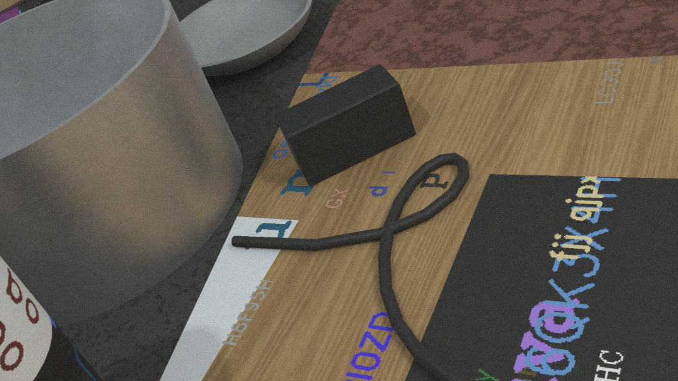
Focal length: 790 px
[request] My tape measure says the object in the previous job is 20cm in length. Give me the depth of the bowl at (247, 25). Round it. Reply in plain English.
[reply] The camera is separated from the bowl at (247, 25) by 56cm.
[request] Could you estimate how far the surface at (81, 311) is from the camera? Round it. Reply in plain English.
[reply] The camera sees the surface at (81, 311) at a depth of 37cm.
